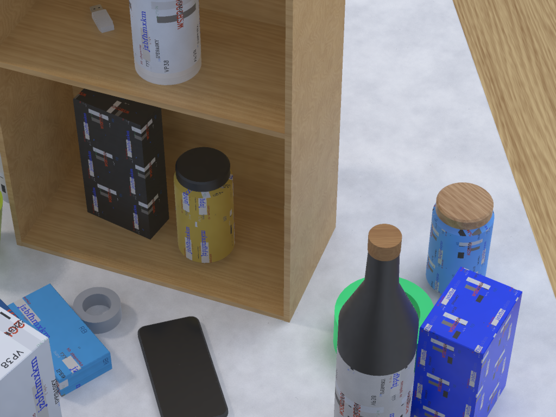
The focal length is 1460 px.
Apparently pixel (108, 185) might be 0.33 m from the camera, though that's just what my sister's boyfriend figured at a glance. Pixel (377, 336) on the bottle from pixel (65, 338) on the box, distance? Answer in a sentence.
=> Going straight from pixel (377, 336) on the bottle to pixel (65, 338) on the box covers 0.39 m.
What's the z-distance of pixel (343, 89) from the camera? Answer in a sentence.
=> Pixel (343, 89) is at a depth of 1.9 m.
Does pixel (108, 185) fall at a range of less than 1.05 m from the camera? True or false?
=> false
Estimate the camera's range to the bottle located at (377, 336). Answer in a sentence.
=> The distance from the camera to the bottle located at (377, 336) is 1.35 m.
